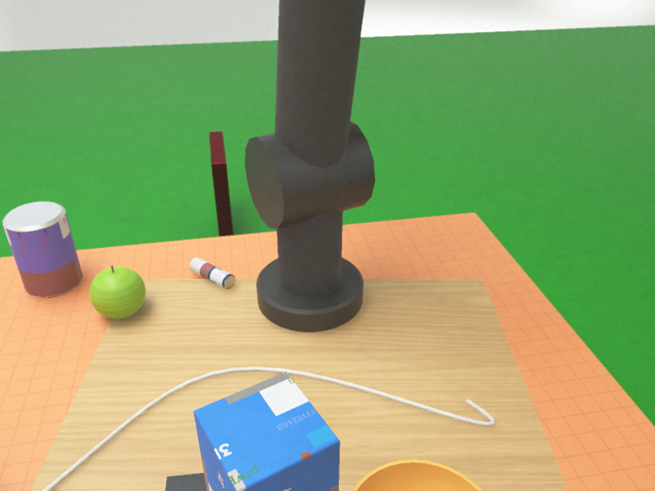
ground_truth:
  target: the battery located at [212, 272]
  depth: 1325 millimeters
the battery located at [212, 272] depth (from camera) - 1325 millimeters.
